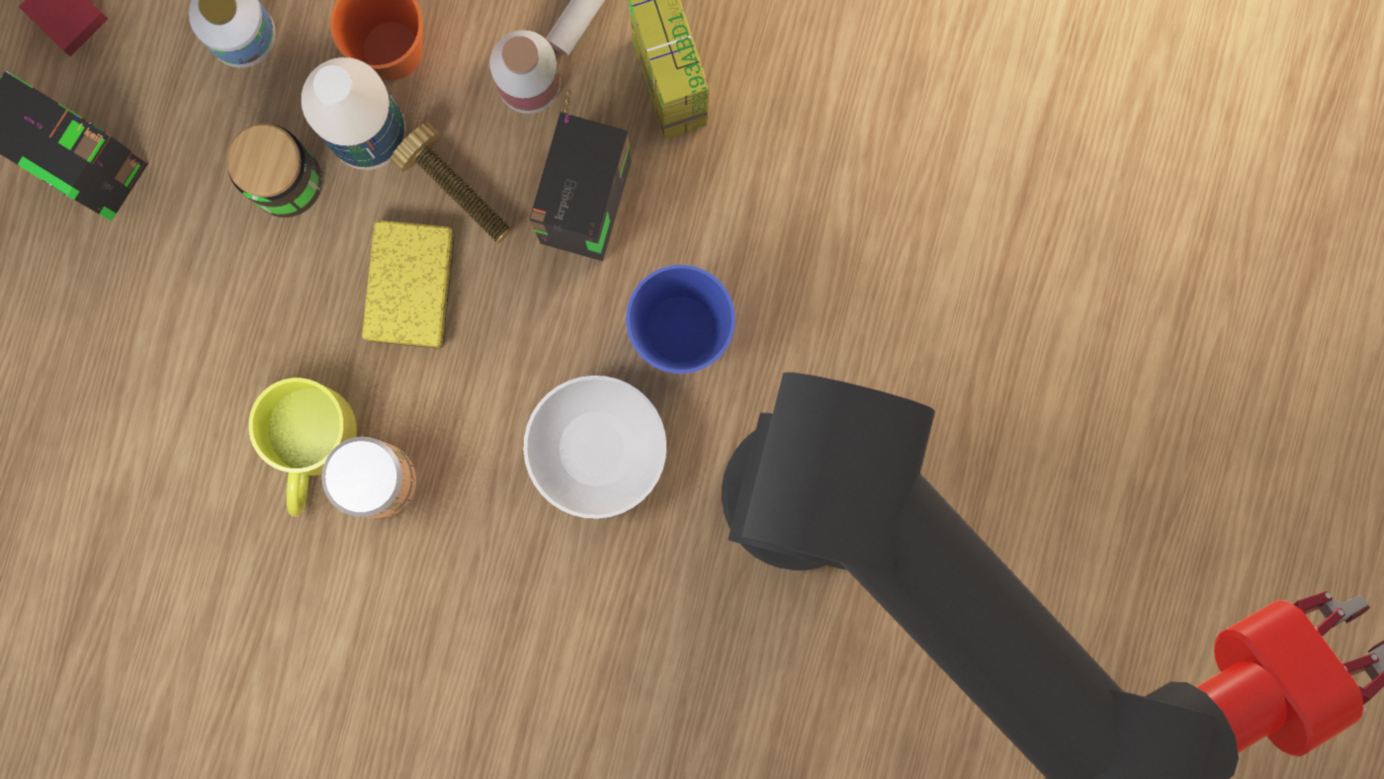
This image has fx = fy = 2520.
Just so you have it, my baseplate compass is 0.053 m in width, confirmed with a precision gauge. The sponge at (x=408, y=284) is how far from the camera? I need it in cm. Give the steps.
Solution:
True span ≈ 7.0 cm
Opposite edges: (368, 280), (448, 288)
Span in the image = √((448 − 368)² + (288 − 280)²) = 80 px
Distance = focal length × true span ÷ span in the image = 2520 × 7.0 ÷ 80 = 220.5 cm
